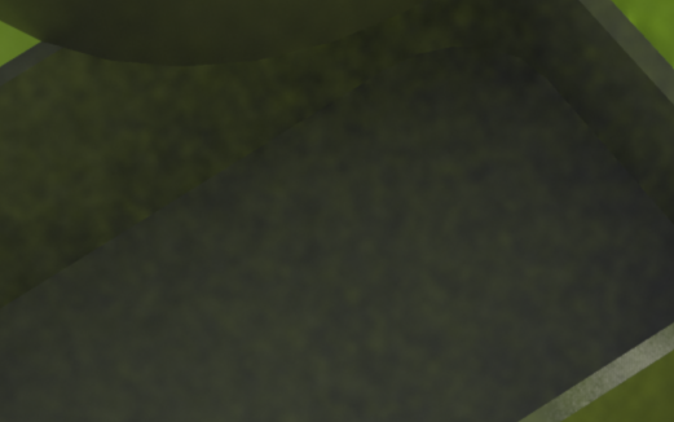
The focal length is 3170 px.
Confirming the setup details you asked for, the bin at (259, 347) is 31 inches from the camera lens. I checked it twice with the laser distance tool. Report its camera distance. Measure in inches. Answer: 31 inches.
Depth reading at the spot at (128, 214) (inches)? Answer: Roughly 32.2 inches.
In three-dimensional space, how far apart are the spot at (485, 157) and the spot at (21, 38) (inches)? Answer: Roughly 5.8 inches.
